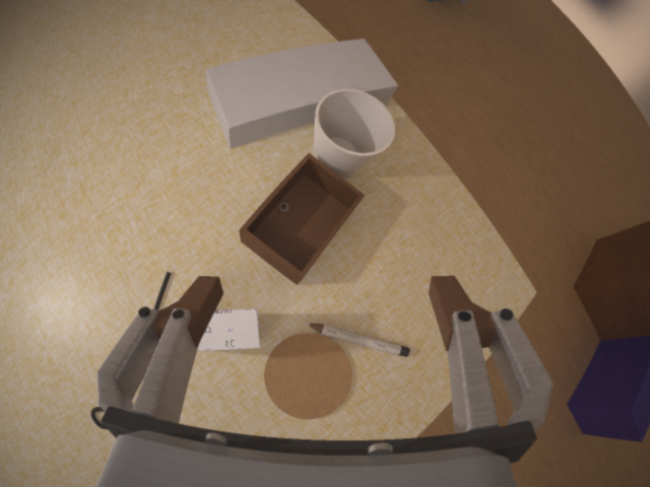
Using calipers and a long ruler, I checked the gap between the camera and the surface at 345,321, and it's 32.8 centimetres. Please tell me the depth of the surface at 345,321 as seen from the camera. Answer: 32.8 centimetres
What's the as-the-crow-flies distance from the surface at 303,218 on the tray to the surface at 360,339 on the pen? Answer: 13.9 centimetres
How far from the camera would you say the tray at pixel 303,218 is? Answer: 34.4 centimetres
